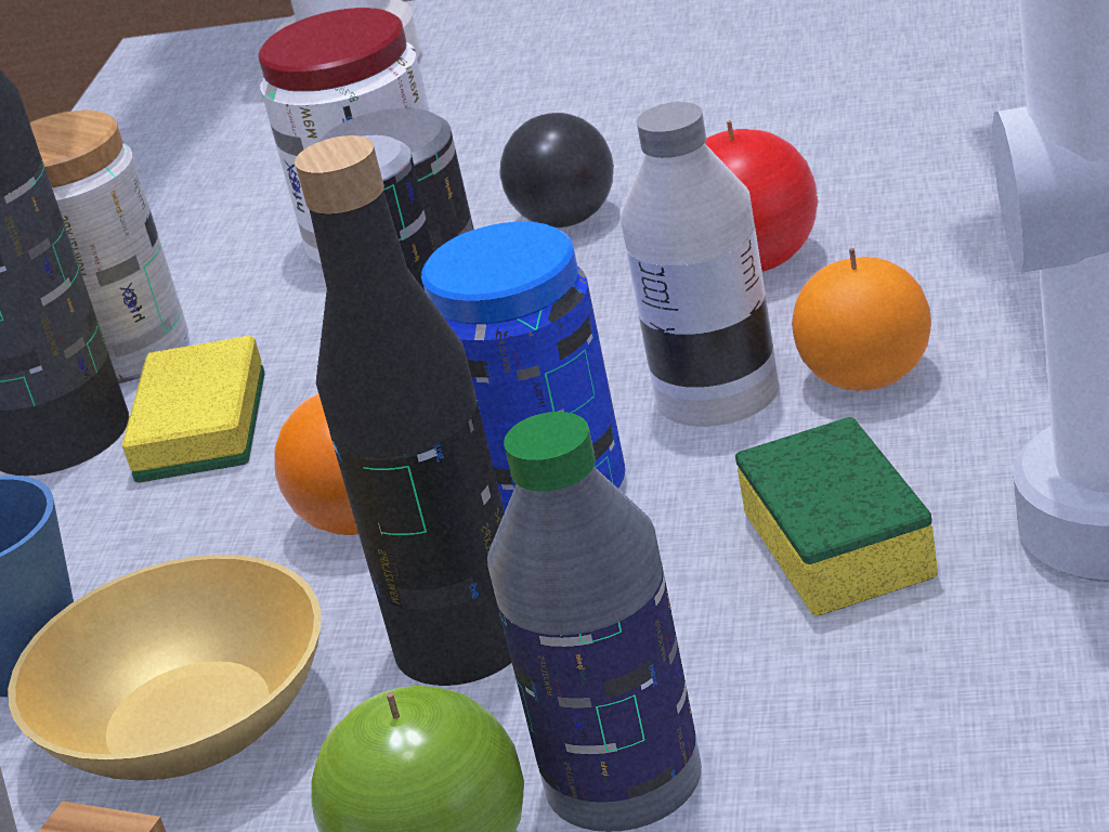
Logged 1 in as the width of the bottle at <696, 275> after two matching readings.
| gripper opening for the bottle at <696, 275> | 1 in |
